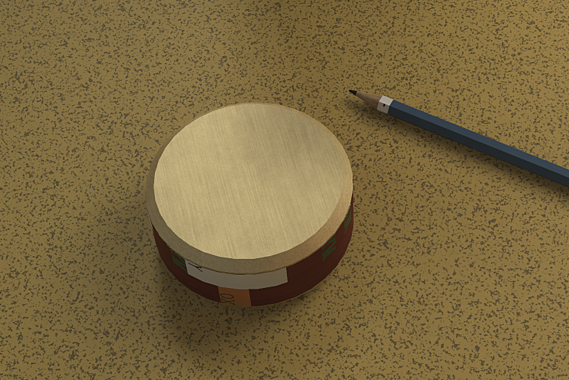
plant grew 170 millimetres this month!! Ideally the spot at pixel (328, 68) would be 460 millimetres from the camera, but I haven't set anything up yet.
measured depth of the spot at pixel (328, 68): 592 millimetres
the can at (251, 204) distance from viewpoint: 509 millimetres
